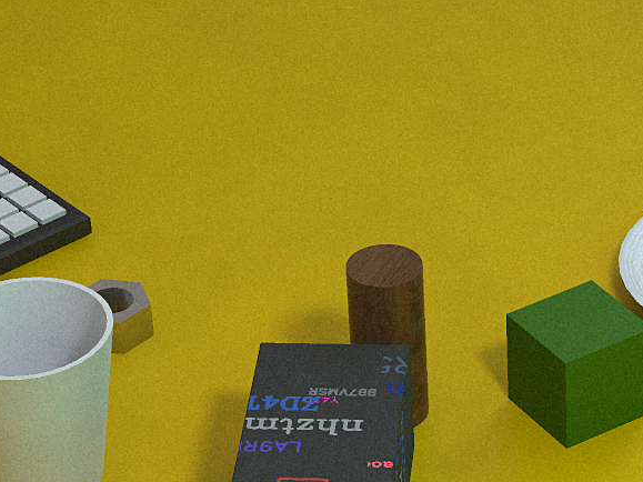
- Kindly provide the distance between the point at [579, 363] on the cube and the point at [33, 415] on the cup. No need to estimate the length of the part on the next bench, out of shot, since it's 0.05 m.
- I get 0.27 m.
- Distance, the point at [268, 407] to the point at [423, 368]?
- 0.11 m or so.
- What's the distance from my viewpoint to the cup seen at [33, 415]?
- The cup seen at [33, 415] sits about 1.52 m away.
